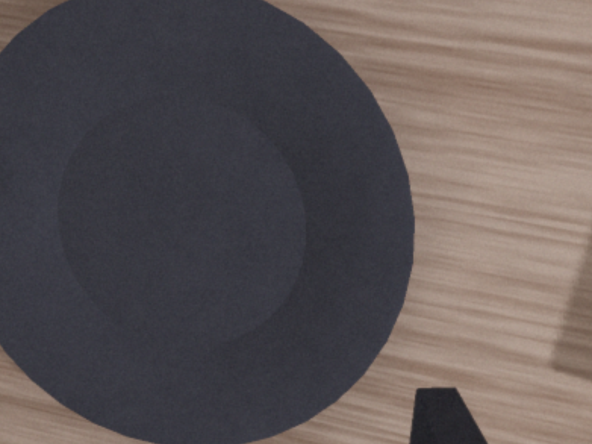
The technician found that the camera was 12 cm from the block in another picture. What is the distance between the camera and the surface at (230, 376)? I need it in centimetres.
About 24.1 centimetres
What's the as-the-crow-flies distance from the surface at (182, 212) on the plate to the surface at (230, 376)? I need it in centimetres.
About 6.7 centimetres
